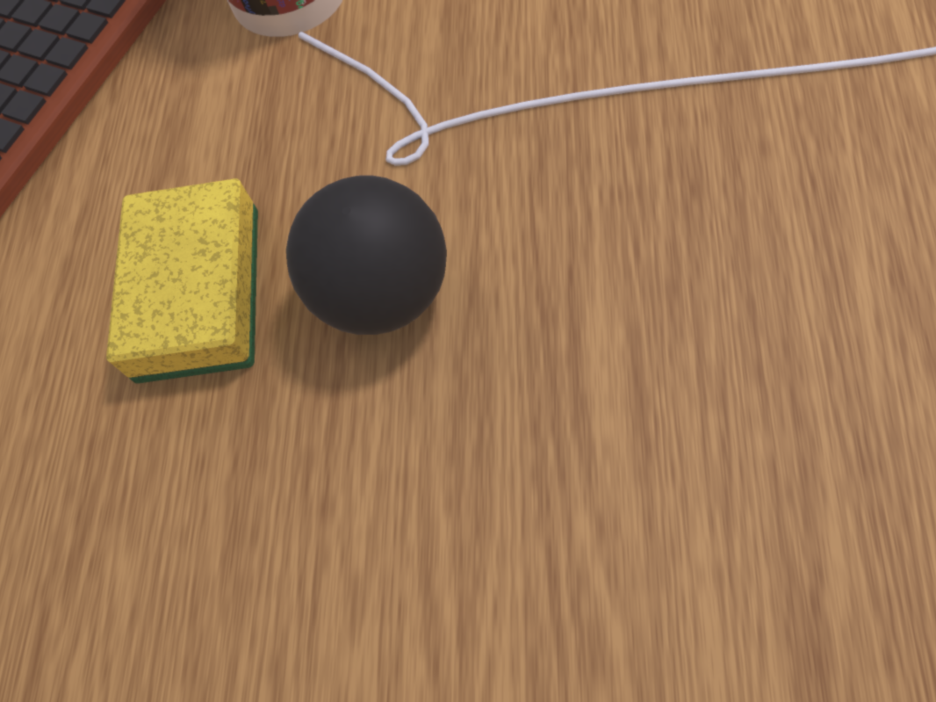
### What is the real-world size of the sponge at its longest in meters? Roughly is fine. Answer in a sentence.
The true length of the sponge, not its pixel size, is 0.09m.

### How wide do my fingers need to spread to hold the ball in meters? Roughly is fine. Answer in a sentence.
The true width of the ball is 0.06m.

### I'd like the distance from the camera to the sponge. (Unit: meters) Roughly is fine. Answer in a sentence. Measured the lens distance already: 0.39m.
The camera sees the sponge at a depth of 0.39m.

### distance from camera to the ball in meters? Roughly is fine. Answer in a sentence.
The scene depth at the ball is 0.34m.

